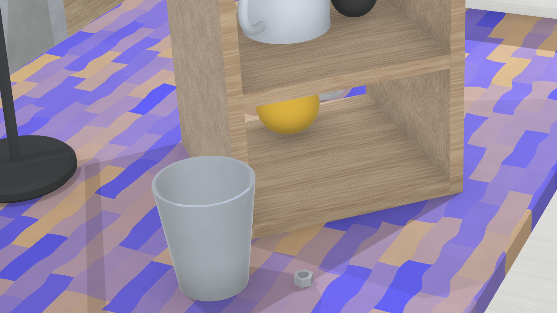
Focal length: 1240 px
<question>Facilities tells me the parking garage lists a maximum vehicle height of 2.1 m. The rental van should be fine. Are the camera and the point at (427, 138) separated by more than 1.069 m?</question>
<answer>yes</answer>
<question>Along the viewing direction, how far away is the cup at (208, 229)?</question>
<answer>Maybe 1.068 m.</answer>
